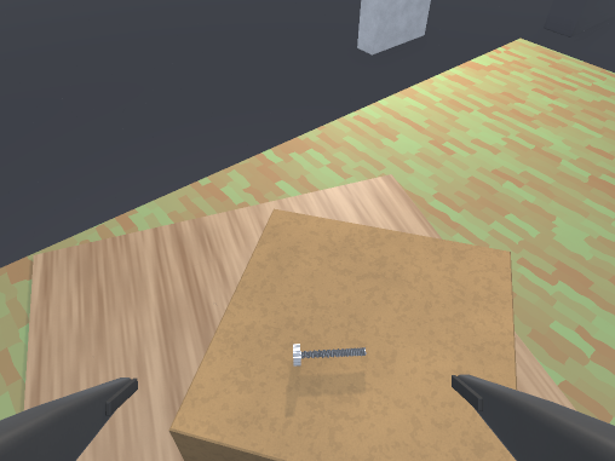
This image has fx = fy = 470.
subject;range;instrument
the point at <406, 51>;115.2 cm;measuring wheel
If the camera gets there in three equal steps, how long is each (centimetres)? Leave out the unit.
38.4
